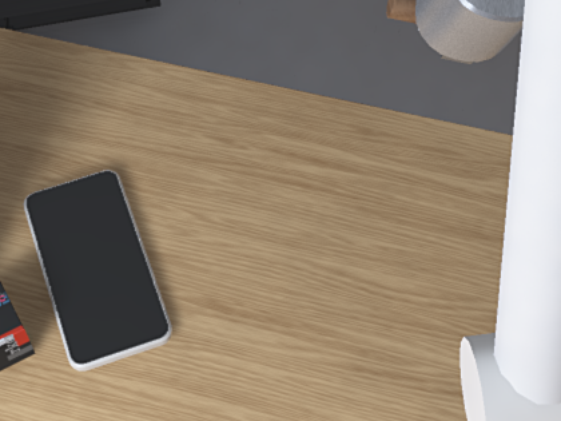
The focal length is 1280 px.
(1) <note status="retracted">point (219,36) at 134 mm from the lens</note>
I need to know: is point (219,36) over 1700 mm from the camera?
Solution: yes
